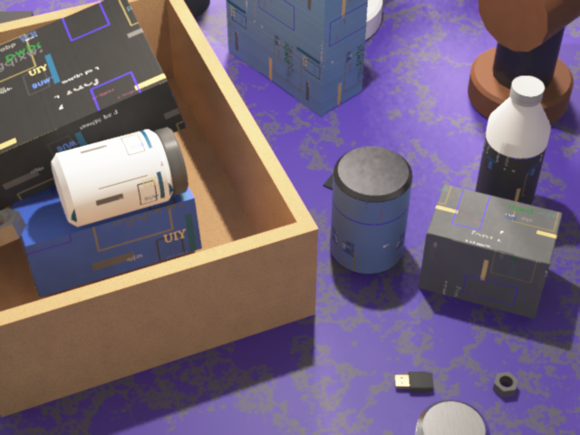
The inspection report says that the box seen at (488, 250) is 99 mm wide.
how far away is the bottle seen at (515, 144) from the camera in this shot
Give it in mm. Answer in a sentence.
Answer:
Measured from the camera, the bottle seen at (515, 144) is 868 mm away.
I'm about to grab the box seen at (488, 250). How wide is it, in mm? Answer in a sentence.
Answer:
The width of the box seen at (488, 250) is 99 mm.
